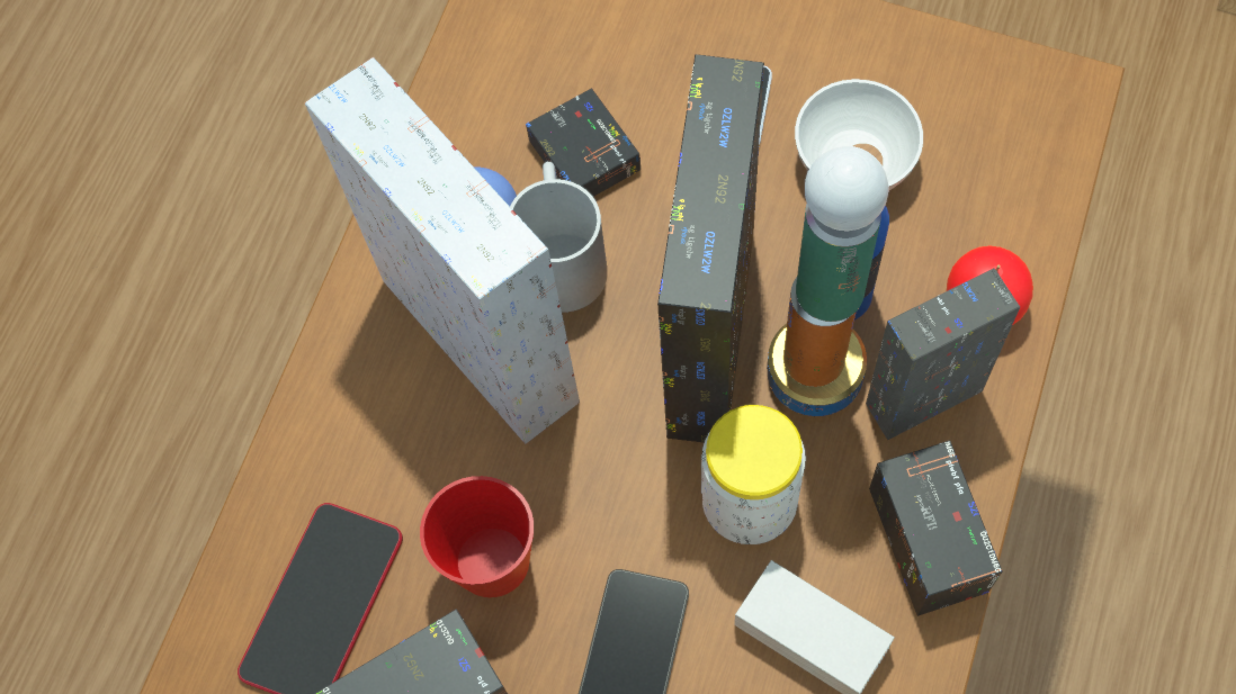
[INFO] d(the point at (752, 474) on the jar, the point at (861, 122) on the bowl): 42 cm.
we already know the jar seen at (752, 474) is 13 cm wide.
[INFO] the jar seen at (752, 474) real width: 13 cm.
